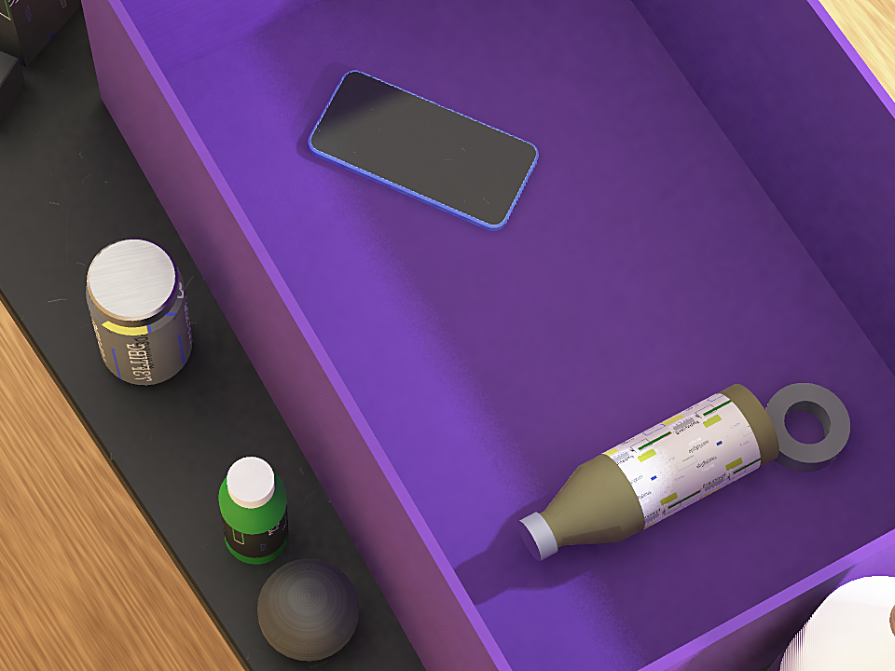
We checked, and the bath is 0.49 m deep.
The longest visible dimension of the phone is 0.16 m.
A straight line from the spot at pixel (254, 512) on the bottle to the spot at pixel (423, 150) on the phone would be 0.34 m long.
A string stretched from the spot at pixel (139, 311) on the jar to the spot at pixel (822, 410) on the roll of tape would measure 0.48 m.
